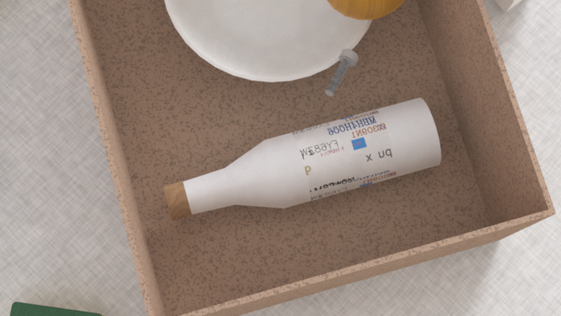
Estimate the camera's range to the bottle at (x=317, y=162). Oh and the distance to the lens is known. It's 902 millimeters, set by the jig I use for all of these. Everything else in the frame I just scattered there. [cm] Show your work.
Distance from the camera = 90.2 cm (given)
No estimate is needed, so the answer is 90.2 cm.
